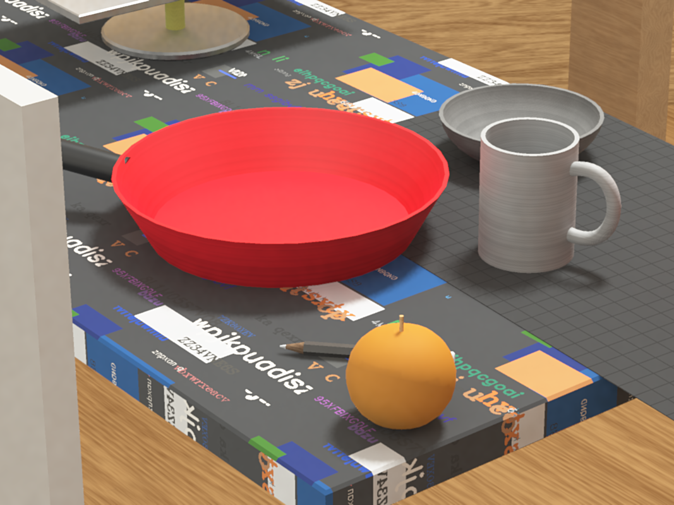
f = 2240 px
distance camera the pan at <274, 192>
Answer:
1.66 metres
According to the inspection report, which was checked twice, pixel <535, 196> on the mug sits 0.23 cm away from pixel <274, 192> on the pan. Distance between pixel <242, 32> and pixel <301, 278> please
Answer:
0.49 metres
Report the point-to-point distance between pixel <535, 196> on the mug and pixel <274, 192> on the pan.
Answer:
About 0.23 metres, going by the photo. Is 0.23 cm a typo?
